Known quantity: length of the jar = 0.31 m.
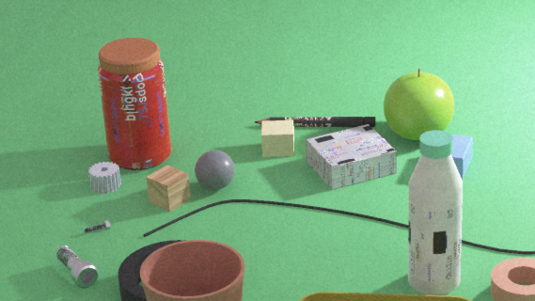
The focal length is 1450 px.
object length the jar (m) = 0.31
